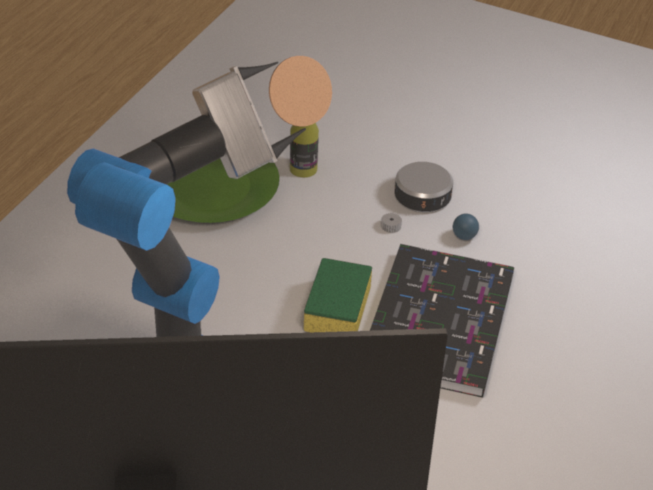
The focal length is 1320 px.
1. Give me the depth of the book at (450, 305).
roughly 175.7 centimetres
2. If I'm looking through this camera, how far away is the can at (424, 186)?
roughly 191.7 centimetres
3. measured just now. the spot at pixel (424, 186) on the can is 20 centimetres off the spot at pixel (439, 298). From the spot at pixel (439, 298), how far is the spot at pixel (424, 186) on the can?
20 centimetres
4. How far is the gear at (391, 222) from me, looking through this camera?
roughly 173.7 centimetres
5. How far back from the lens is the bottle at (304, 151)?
roughly 179.2 centimetres
